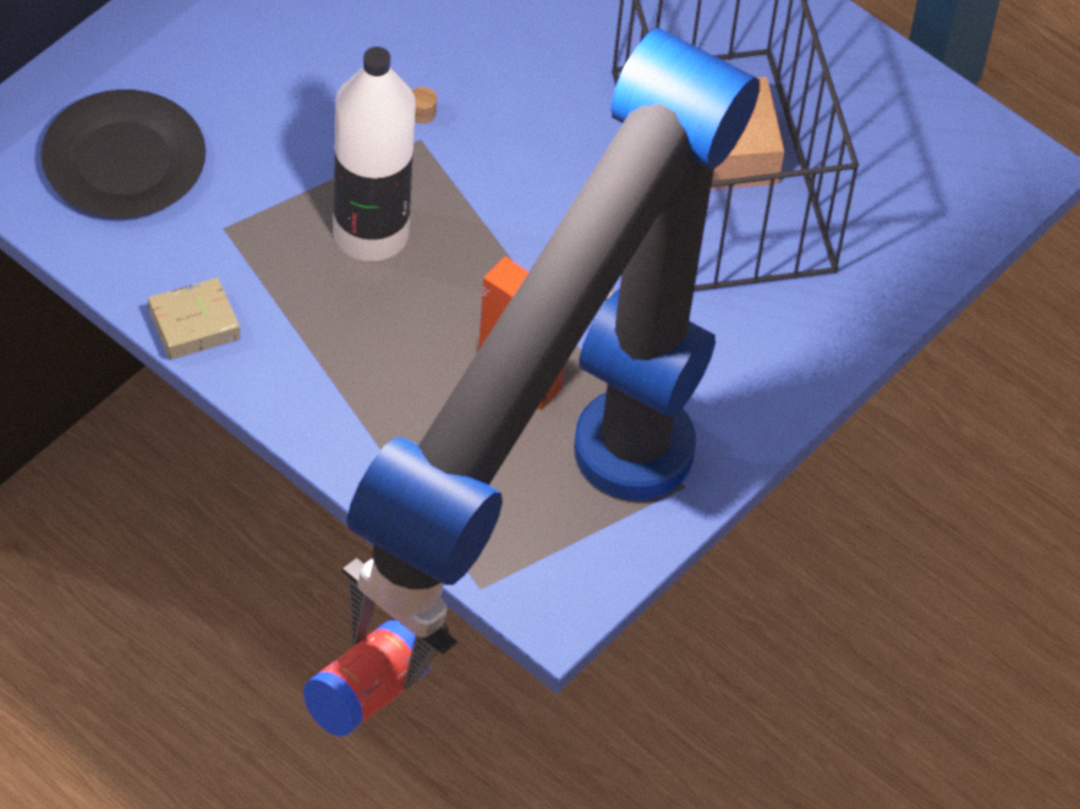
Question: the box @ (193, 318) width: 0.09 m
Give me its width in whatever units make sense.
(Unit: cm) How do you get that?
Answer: Real size ~ 9.0 cm (given)
No estimate is needed, so the answer is 9.0 cm.
